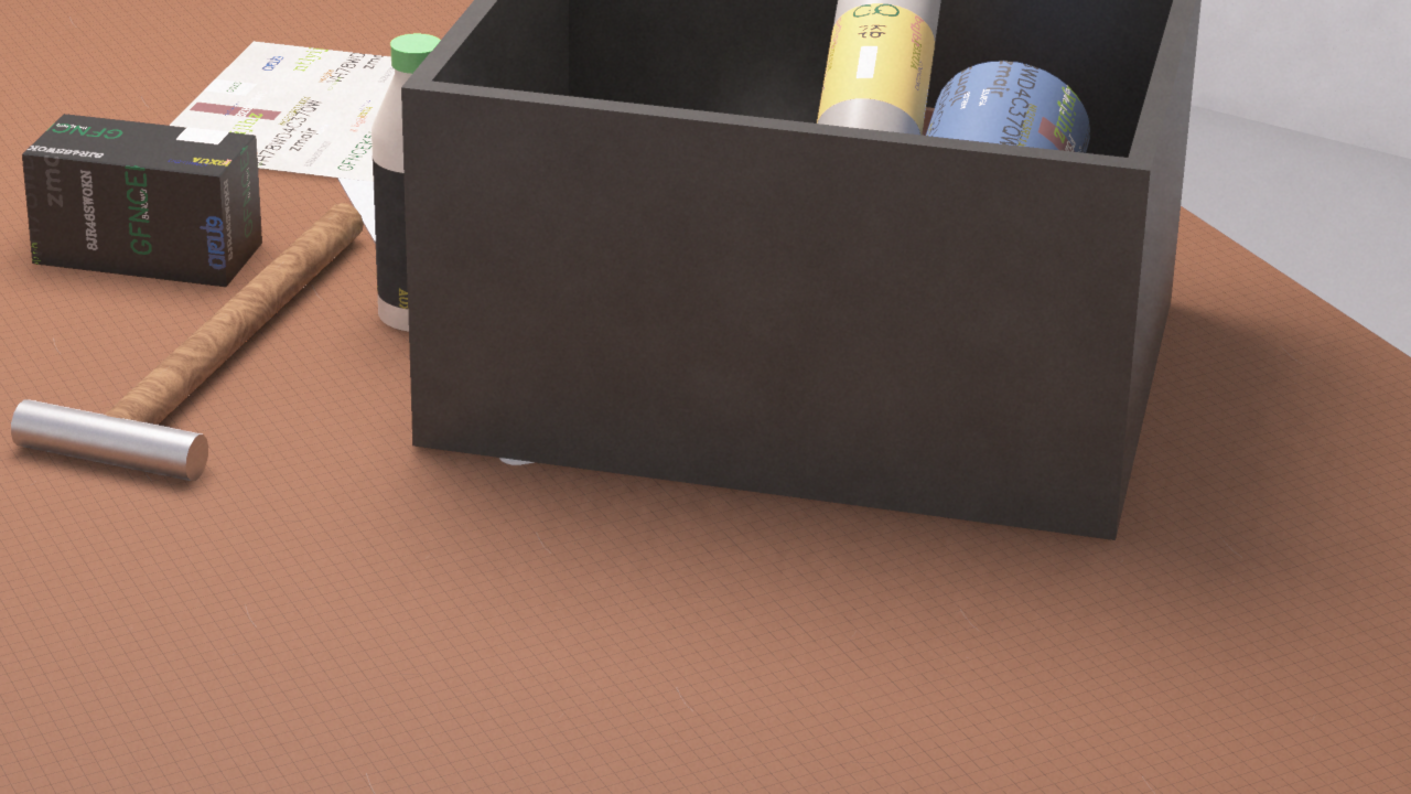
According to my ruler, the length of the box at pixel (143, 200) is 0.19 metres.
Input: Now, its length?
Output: The span of the box at pixel (143, 200) along its longest direction is 0.19 metres.
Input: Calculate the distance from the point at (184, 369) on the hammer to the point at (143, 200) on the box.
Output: A straight line from the point at (184, 369) on the hammer to the point at (143, 200) on the box would be 0.22 metres long.
